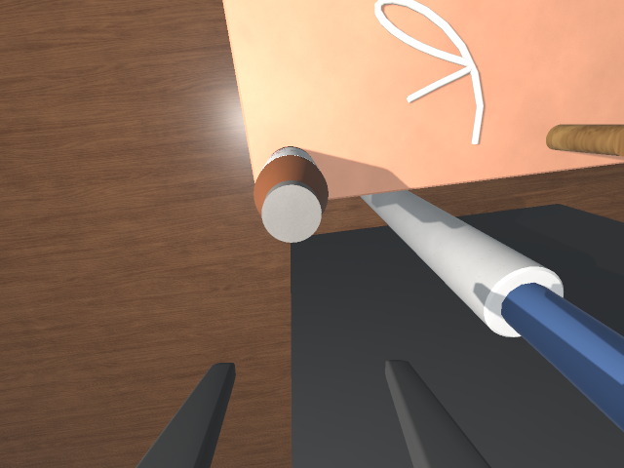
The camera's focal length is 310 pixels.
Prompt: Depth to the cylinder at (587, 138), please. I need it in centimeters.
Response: 25.5

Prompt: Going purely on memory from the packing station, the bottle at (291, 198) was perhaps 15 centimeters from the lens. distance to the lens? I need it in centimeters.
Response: 15.1

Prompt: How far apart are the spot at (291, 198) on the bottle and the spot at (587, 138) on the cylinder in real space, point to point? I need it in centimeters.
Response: 26.8

